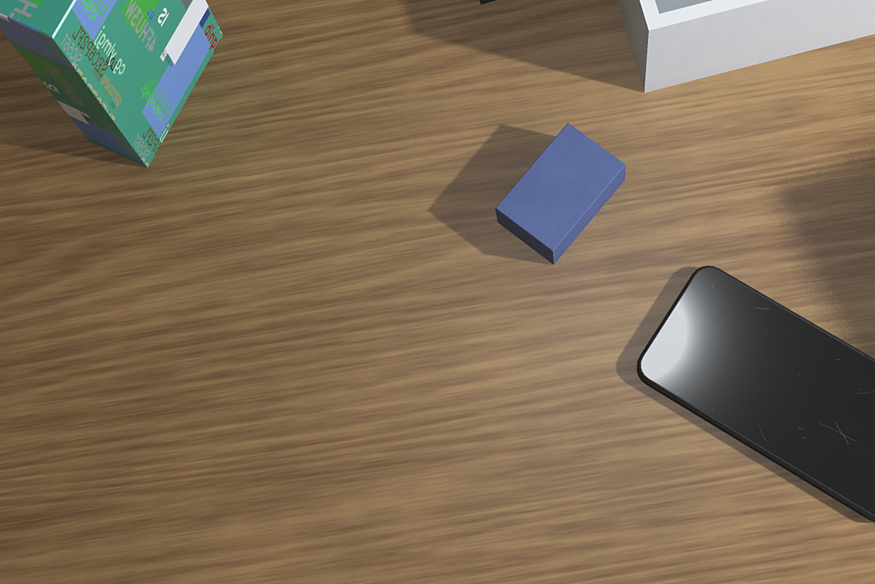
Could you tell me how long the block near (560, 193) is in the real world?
61 millimeters

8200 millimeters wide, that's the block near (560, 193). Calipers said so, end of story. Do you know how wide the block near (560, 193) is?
That 8200 millimeters doesn't fit this picture. I'd estimate 41 millimeters.

